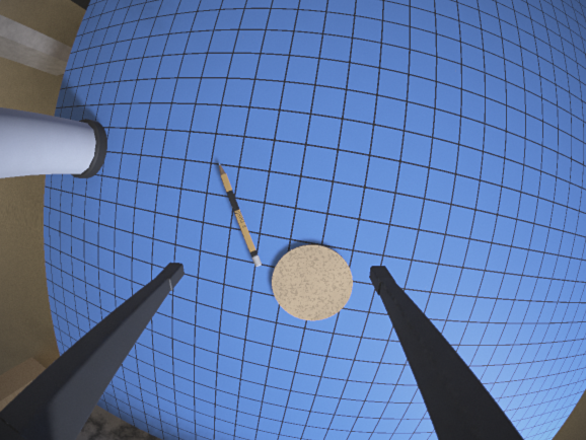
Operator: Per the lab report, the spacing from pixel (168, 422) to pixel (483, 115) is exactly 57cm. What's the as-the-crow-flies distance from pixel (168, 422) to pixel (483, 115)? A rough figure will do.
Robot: 57cm
